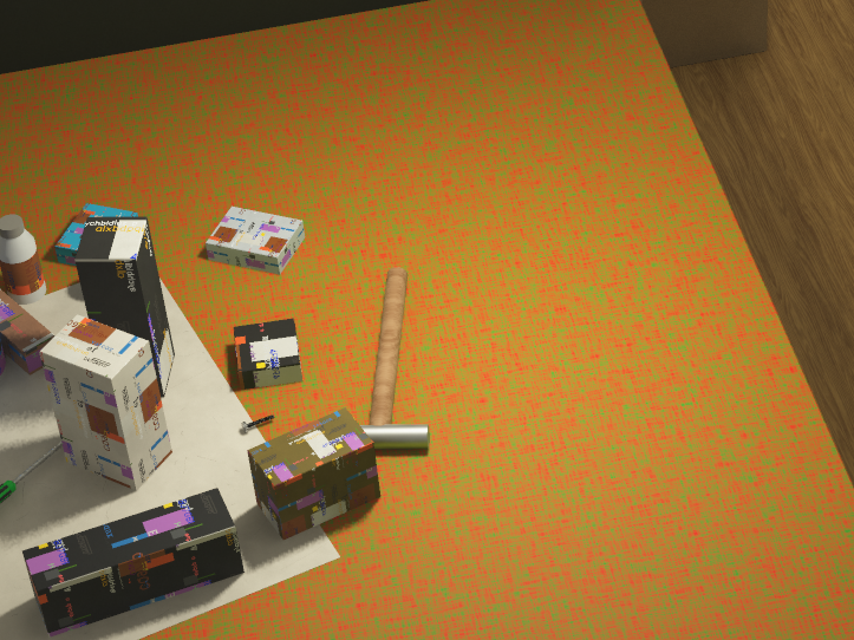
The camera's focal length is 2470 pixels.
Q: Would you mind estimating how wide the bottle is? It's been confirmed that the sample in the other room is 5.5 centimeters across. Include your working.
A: Distance from the camera ≈ 291.9 cm
Endpoints: (0, 263), (37, 254)
Span in pixels = √((37 - 0)² + (263 - 254)²) = 38 px
True span = distance from the camera · span in pixels / focal length = 291.9 · 38 / 2470 = 4.5 cm
